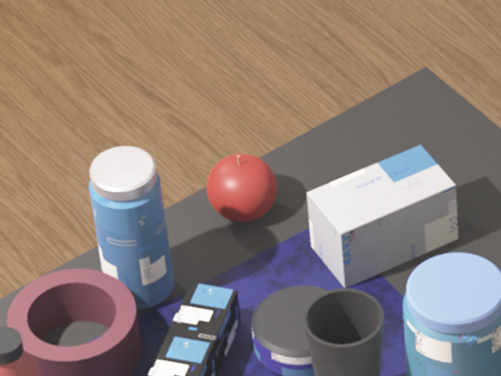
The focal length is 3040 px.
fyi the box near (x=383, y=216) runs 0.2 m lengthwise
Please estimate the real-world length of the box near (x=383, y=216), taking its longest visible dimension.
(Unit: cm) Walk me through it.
True size ≈ 20.0 cm (as stated)
So the length is 20.0 cm.
